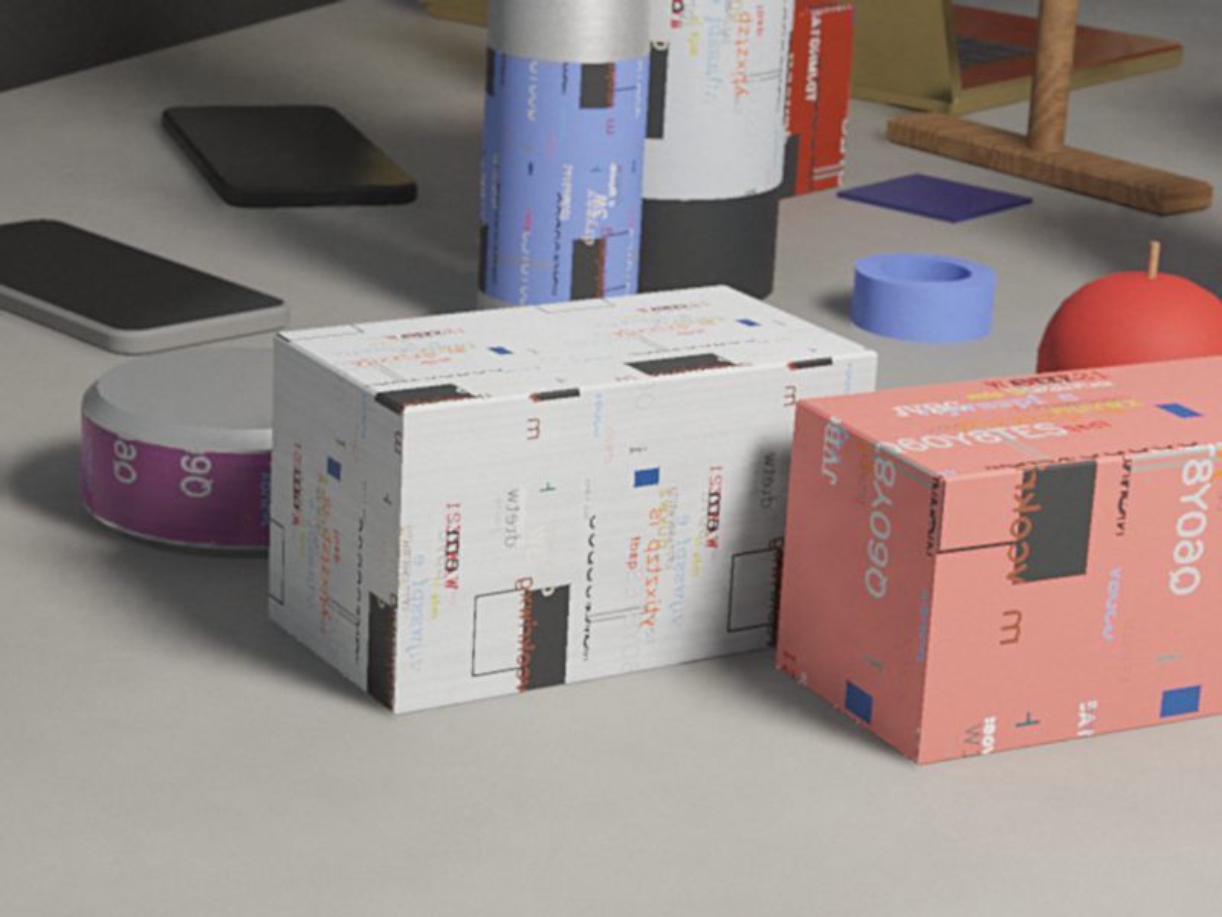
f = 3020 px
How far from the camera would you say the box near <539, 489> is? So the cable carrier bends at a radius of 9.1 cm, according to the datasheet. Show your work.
True size ≈ 12.5 cm
Edges: (271, 530), (789, 476)
Apparent size = √((789 − 271)² + (530 − 476)²) = 521 px
Depth = focal length × true size ÷ apparent size = 3020 × 12.5 ÷ 521 = 72.5 cm
